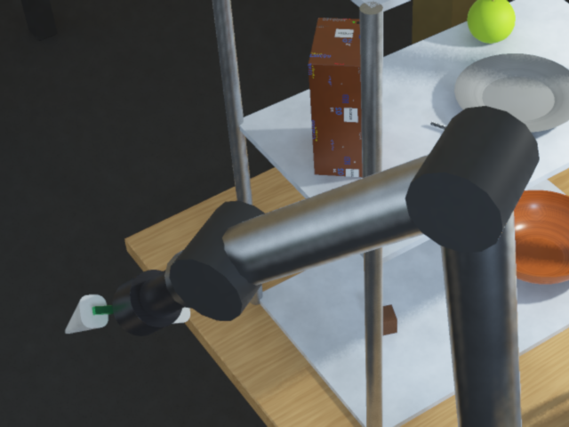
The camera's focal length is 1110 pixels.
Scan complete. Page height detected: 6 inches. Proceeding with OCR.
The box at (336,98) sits 47 inches from the camera.
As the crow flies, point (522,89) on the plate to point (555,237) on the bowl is 13 inches.
